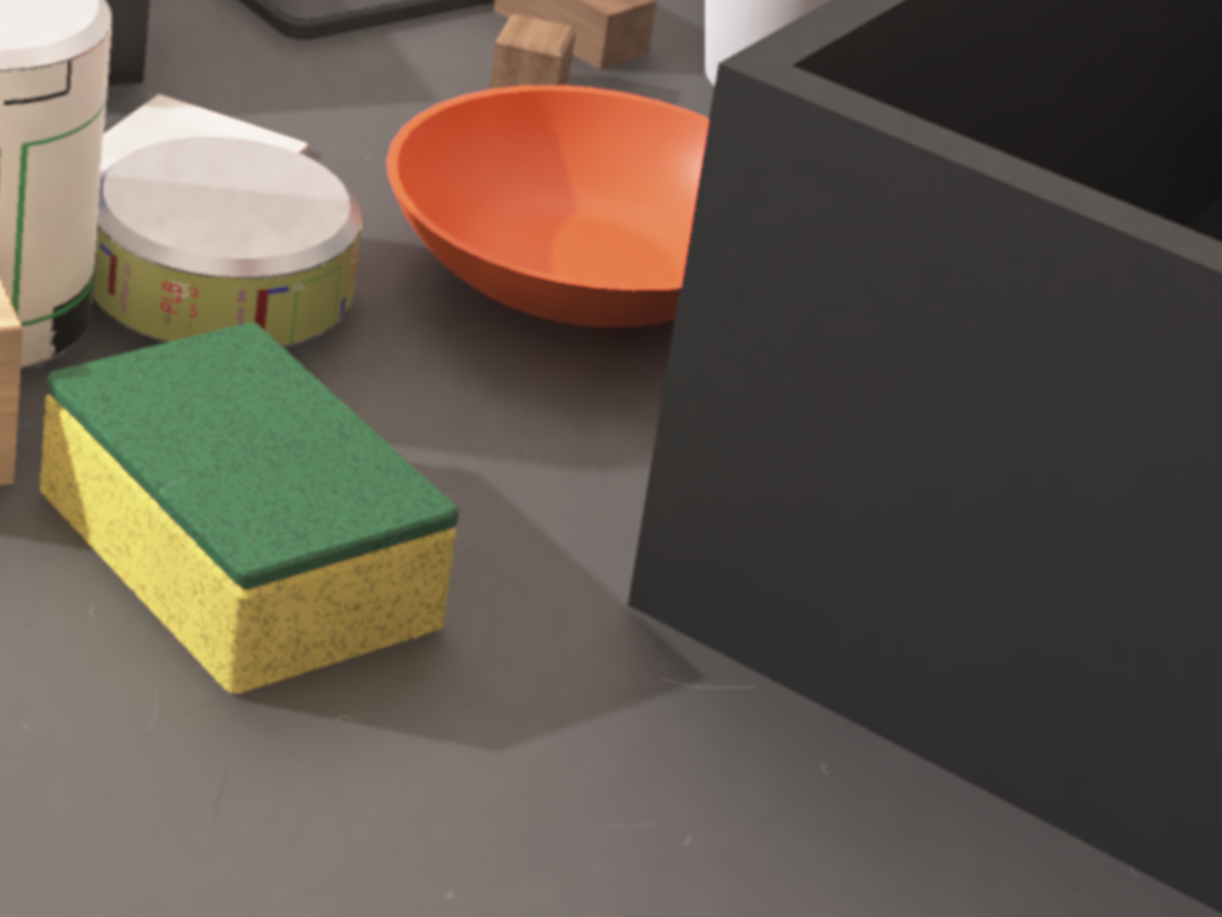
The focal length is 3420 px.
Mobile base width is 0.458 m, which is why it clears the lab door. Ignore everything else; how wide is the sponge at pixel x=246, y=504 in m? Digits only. 0.079
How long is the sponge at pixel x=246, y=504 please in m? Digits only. 0.114
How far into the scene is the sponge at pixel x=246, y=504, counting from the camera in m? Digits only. 0.905
